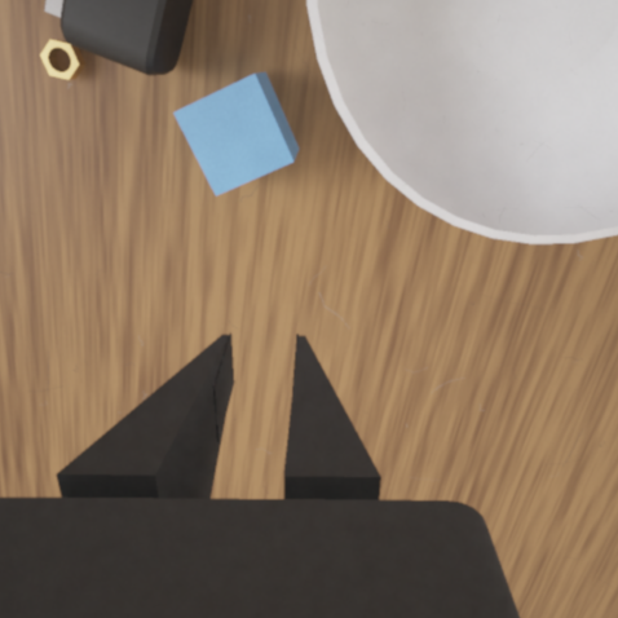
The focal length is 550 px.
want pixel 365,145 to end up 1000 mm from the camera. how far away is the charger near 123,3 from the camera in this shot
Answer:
178 mm, roughly.
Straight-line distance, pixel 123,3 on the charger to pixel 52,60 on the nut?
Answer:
Roughly 57 mm in a straight line.
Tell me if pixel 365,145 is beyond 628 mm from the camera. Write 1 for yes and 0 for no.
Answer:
0
